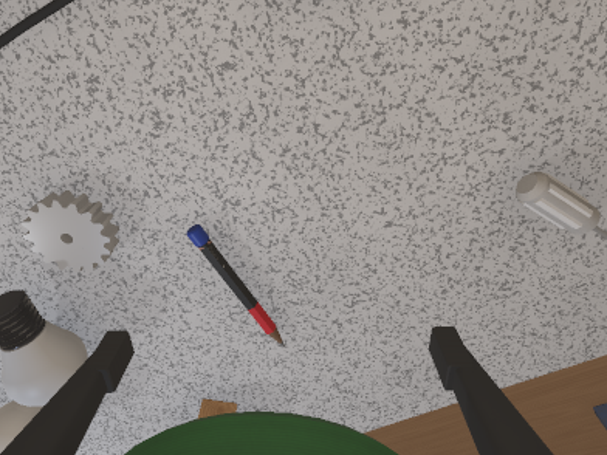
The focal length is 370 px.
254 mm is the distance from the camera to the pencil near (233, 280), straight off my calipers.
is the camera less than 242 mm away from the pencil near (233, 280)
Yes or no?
no
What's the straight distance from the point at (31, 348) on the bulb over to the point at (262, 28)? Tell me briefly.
252 mm
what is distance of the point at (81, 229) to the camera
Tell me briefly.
Depth: 226 mm.
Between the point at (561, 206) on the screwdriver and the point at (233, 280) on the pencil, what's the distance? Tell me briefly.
It comes to 202 mm.
